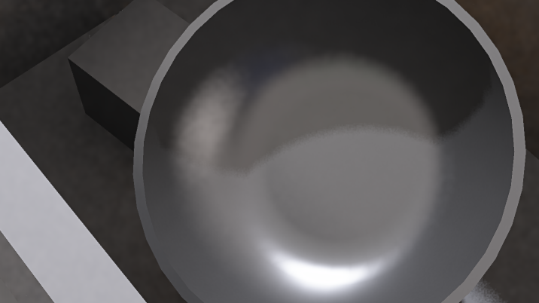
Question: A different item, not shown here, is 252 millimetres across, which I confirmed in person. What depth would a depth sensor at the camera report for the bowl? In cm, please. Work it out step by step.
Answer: True span ≈ 11.3 cm
Endpoints: (187, 301), (471, 16)
Apparent span = √((471 − 187)² + (301 − 16)²) = 402 px
Focal length ≈ 990 px
Depth = focal length × true span / apparent span = 990 × 11.3 / 402 = 27.8 cm
